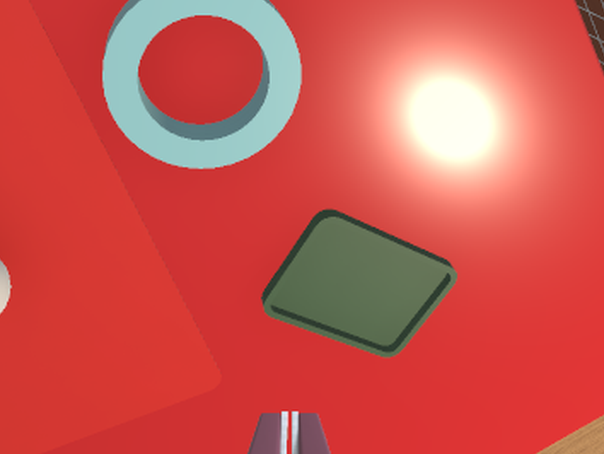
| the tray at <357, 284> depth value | 527 millimetres |
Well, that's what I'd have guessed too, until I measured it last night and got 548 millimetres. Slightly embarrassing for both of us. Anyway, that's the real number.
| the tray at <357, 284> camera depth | 548 millimetres |
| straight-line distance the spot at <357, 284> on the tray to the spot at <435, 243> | 69 millimetres |
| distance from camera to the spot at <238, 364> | 571 millimetres |
